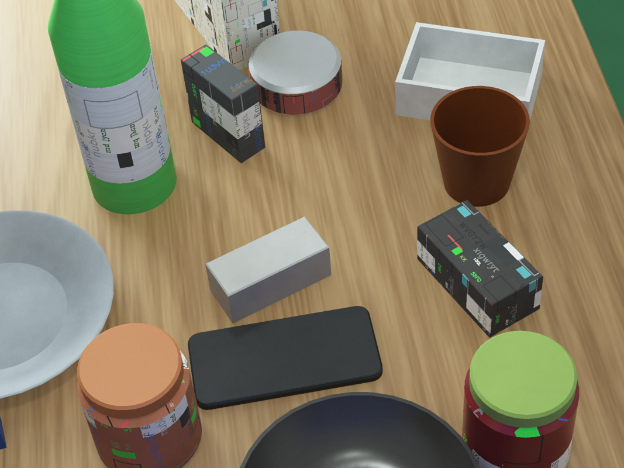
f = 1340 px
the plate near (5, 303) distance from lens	109.6 cm
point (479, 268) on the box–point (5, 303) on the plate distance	38.8 cm
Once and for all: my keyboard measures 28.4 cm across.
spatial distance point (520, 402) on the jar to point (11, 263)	46.3 cm
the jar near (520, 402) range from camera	89.2 cm
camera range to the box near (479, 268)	104 cm
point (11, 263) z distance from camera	112.3 cm
